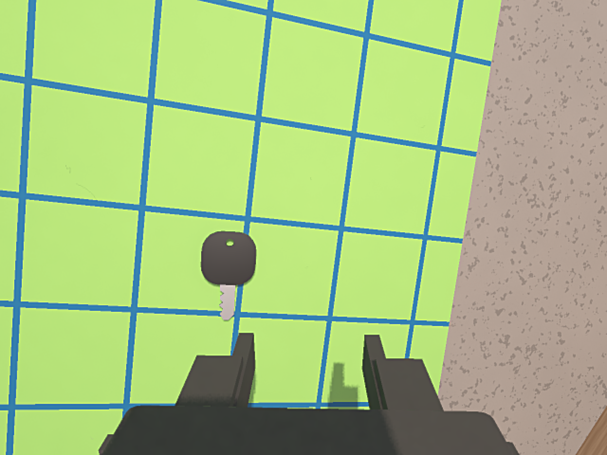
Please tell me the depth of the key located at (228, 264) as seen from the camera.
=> ~18.5 cm
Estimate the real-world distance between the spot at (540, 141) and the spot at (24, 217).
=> ~28.4 cm
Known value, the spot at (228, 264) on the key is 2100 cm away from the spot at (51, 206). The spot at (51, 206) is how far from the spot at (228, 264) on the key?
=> I think there's been a mix-up: it looks like 8.7 cm, not 2100 cm.
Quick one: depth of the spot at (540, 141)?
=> ~21.8 cm
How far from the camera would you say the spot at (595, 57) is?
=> ~21.9 cm
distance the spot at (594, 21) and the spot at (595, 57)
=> ~2.1 cm
